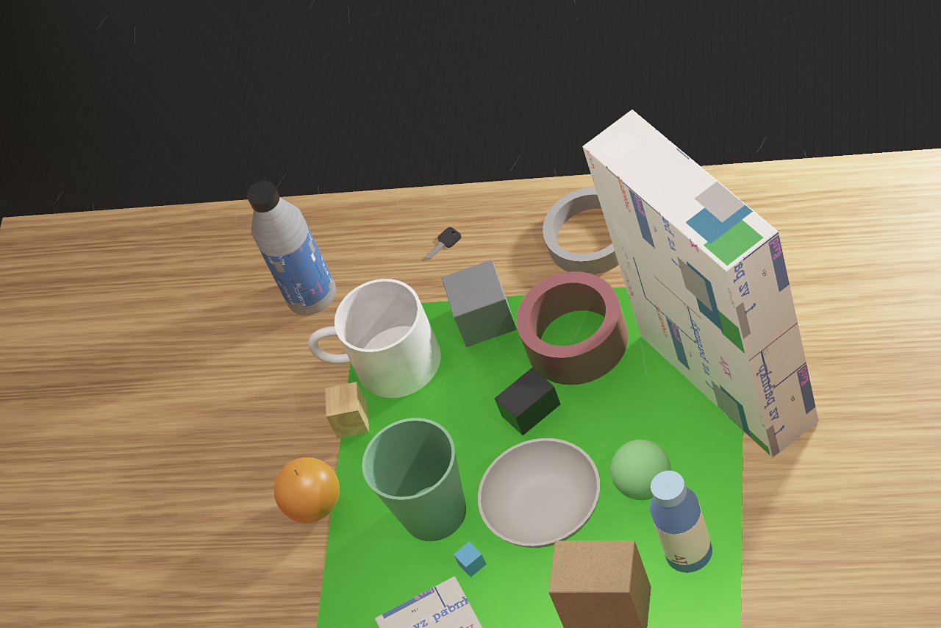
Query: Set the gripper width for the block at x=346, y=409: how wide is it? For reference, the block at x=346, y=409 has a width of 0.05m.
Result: 0.05m
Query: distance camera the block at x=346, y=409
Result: 2.68m
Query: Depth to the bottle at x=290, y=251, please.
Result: 2.73m
